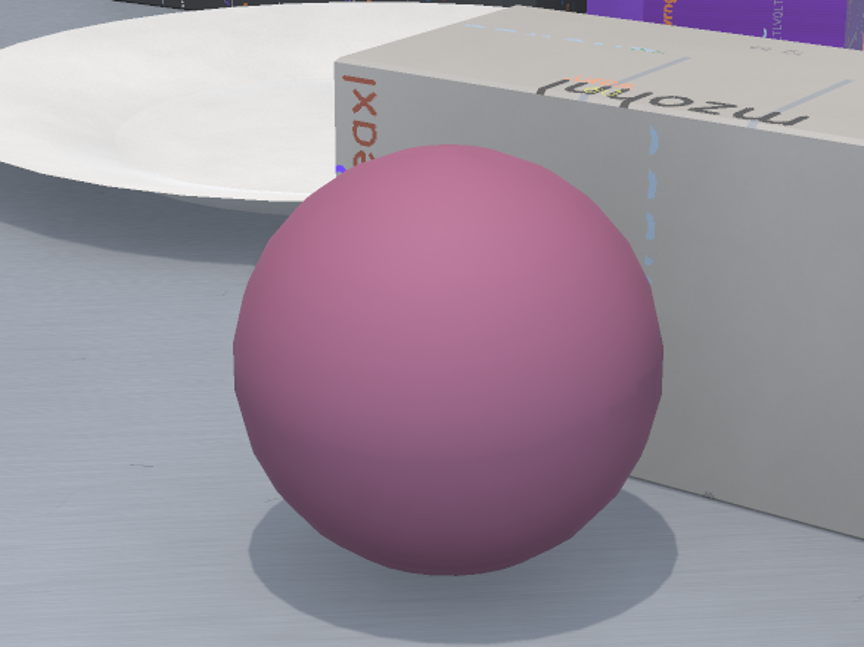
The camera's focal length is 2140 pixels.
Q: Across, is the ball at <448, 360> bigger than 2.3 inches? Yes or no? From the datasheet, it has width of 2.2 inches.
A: no
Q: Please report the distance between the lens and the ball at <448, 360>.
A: 10.2 inches
